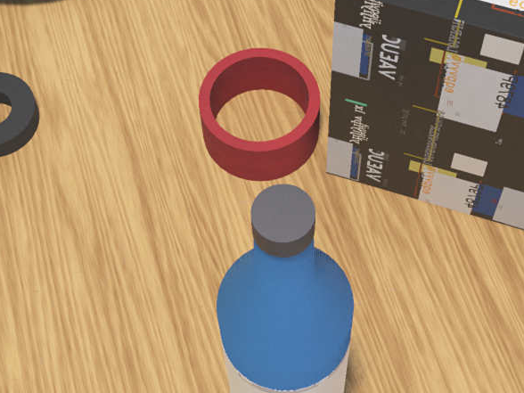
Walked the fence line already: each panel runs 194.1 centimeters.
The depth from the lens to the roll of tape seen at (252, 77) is 87.8 centimeters.
